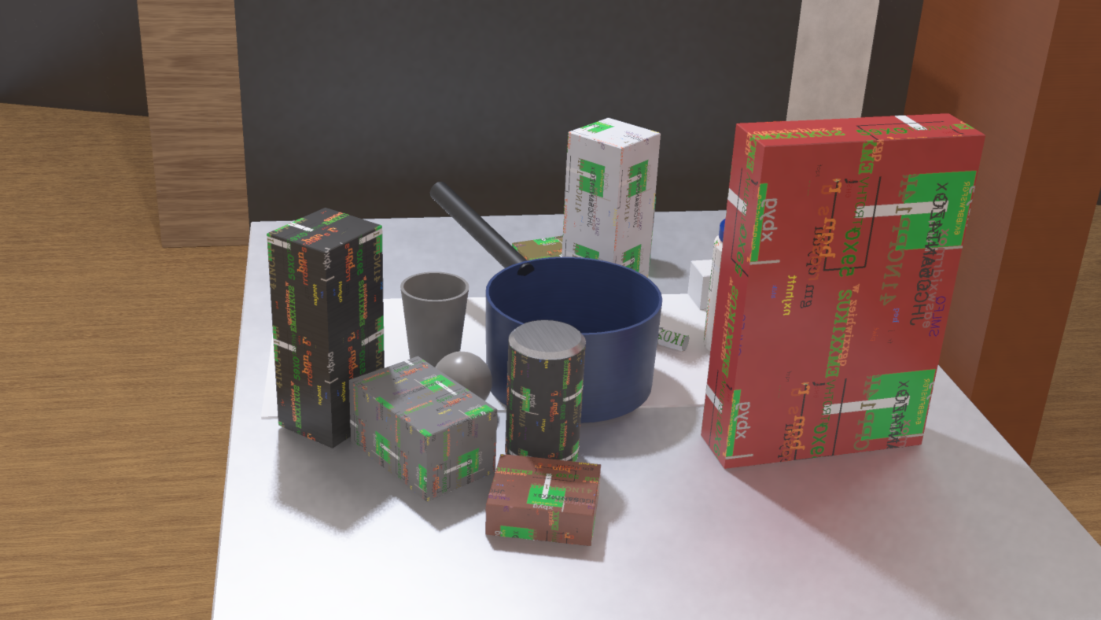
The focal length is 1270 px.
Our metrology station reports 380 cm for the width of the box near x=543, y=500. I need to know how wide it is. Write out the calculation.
380 cm can't be right, so I'll go by the picture.
Depth ≈ 102.8 cm
Edges: (489, 493), (596, 505)
Size in pixels = √((596 - 489)² + (505 - 493)²) = 108 px
True size = depth × size in pixels / focal length = 102.8 × 108 / 1270 = 8.7 cm
